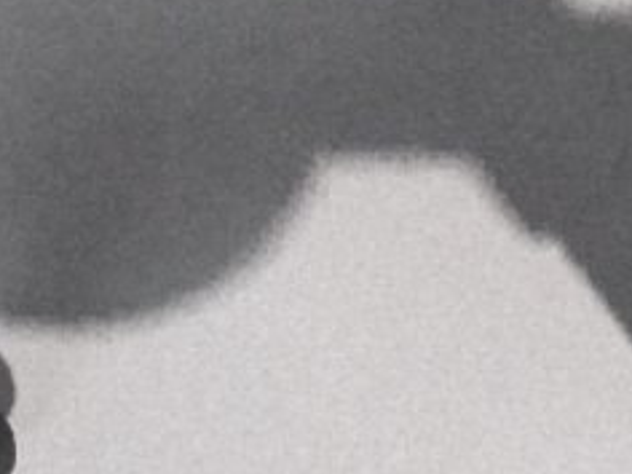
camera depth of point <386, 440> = 121 mm
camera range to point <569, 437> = 119 mm
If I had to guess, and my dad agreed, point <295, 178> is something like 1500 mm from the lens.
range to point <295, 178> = 108 mm
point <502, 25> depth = 99 mm
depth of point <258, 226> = 111 mm
